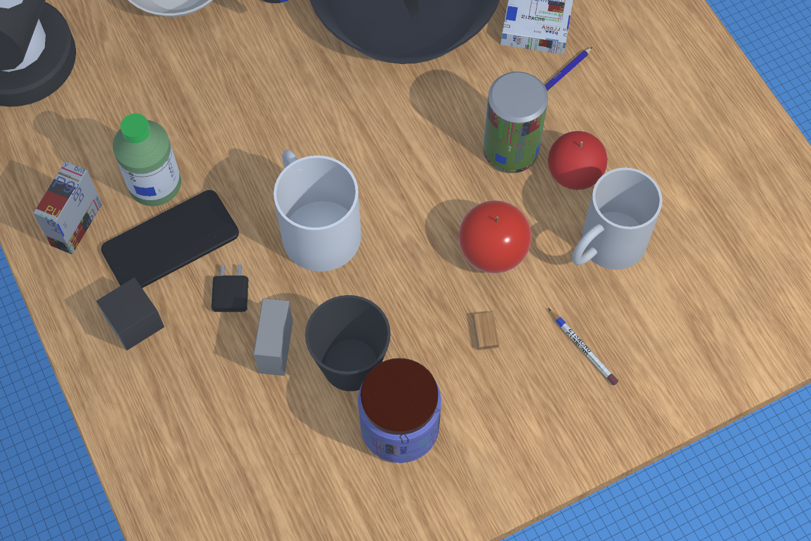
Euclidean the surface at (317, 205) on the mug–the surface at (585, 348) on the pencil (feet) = 1.1
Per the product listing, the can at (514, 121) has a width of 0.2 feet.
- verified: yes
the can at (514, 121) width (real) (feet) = 0.2
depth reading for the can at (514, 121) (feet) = 4.6
